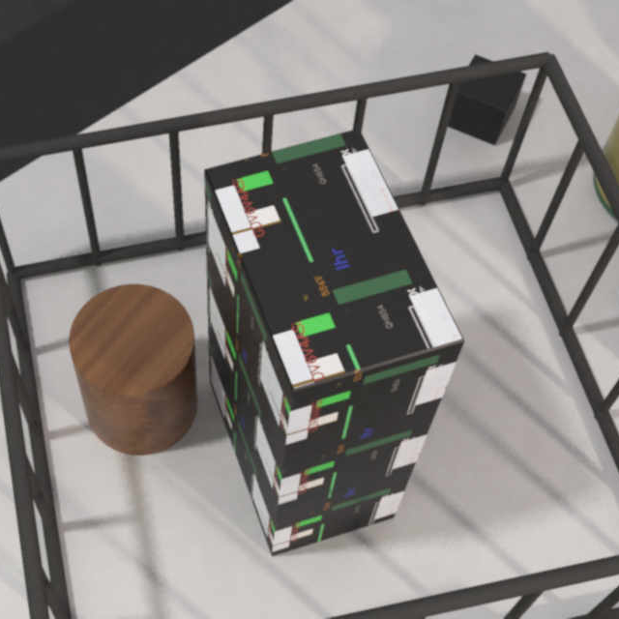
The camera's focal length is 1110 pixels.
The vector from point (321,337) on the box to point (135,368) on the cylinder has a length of 5.5in.
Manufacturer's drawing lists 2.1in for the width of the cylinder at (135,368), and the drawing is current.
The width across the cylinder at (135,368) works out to 2.1in.
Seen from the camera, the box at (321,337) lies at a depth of 14.5in.
